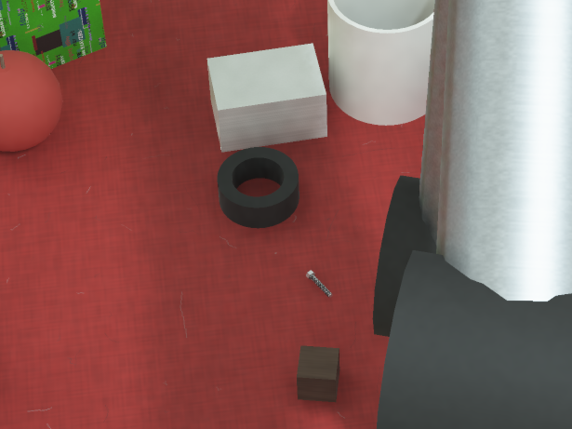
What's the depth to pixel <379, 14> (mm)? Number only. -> 1168
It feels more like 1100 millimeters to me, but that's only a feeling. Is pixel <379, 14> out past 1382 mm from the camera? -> no
